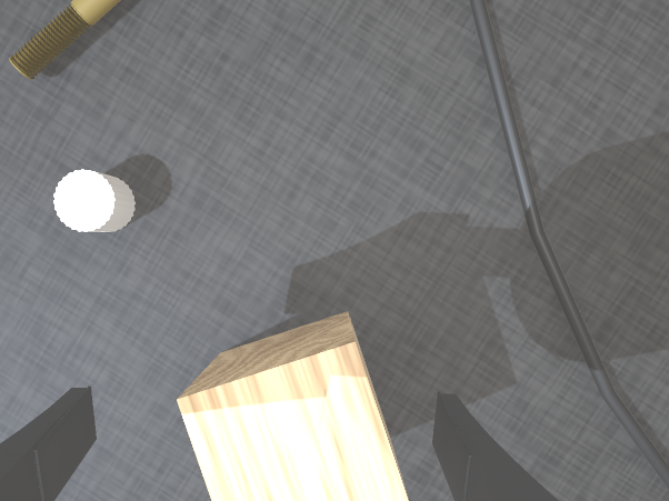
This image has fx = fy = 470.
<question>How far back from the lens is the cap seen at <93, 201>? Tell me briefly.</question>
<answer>Depth: 16.4 centimetres.</answer>
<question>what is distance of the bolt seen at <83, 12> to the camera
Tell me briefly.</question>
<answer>Roughly 16.8 centimetres.</answer>
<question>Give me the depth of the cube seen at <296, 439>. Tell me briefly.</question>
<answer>Depth: 13.2 centimetres.</answer>
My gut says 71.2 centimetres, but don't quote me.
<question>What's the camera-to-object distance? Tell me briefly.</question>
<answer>13.2 centimetres, roughly.</answer>
